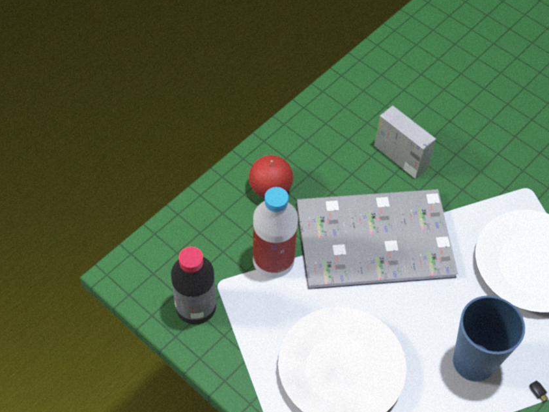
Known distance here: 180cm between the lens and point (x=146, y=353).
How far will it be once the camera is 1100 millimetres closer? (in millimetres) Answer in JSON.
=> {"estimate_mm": 700}
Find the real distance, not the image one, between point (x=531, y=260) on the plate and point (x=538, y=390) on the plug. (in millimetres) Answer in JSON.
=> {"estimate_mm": 168}
